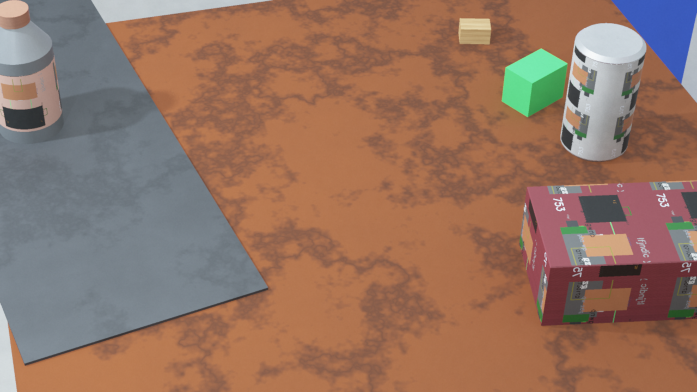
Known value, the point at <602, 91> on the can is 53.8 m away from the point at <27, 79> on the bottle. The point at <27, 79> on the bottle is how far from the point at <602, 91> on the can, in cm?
53.8 m can't be right. It looks like about 53.8 centimeters.
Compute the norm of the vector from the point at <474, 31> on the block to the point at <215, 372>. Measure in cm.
54.4 centimeters
